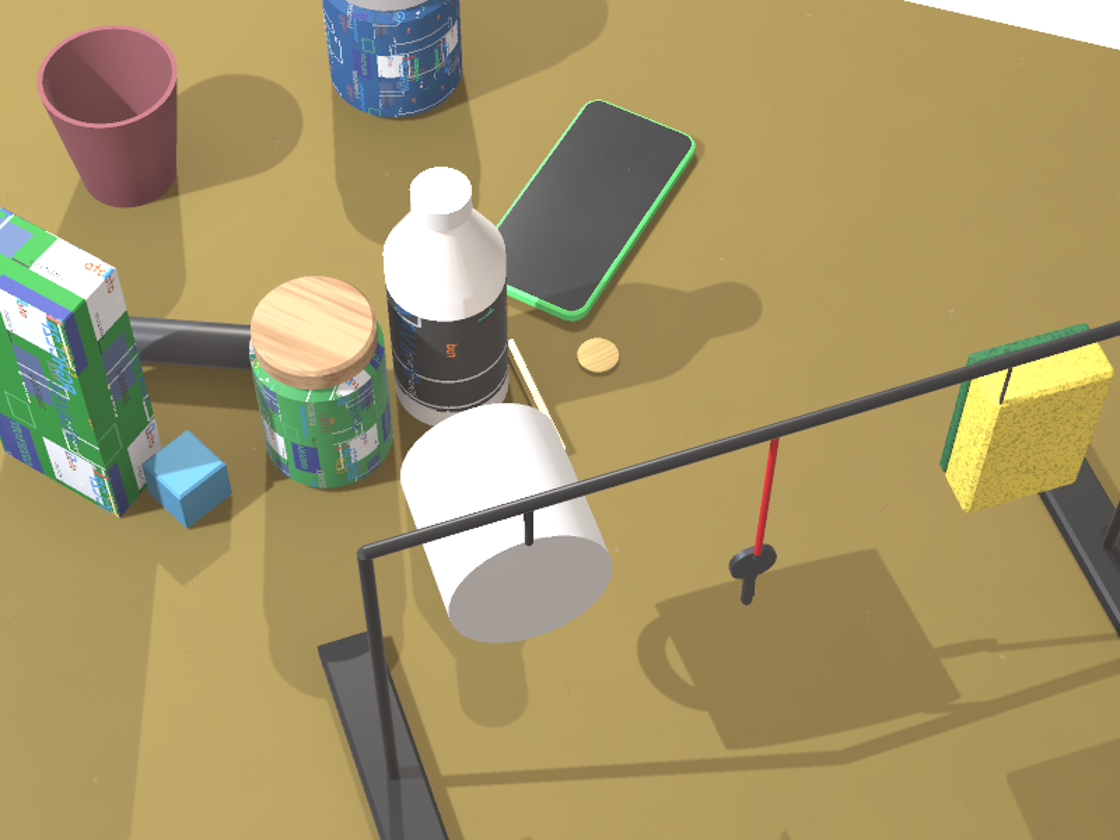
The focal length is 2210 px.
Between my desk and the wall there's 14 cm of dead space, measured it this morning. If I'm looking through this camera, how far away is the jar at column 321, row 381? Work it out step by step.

Actual size ≈ 6.6 cm
Edge pixels: (257, 391), (387, 372)
Size in pixels = sqrt((387 - 257)^2 + (391 - 372)^2) = 131 px
Depth = focal length * actual size / size in pixels = 2210 * 6.6 / 131 = 111.3 cm
